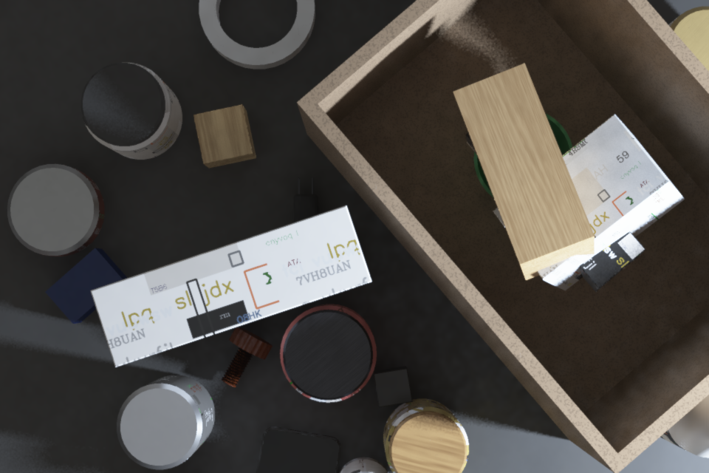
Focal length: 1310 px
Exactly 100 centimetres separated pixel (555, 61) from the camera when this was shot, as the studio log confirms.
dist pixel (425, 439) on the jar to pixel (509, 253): 16.9 centimetres
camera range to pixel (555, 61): 100 centimetres
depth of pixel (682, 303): 99.4 centimetres
